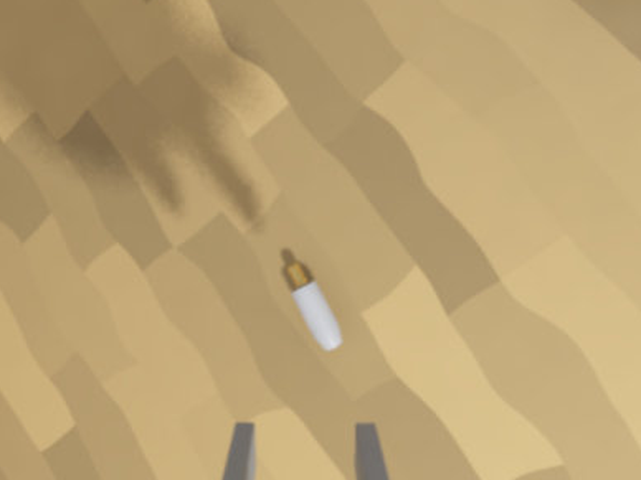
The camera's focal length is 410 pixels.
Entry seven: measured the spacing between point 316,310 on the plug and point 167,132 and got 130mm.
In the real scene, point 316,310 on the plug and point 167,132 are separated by 130mm, point to point.
